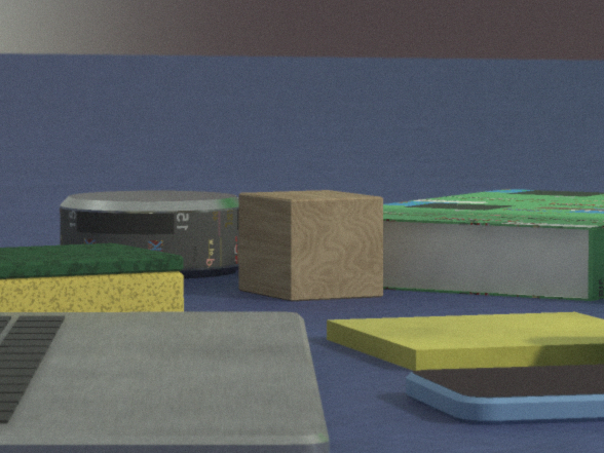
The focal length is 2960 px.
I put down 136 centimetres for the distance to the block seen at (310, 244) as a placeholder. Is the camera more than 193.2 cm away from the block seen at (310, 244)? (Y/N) N
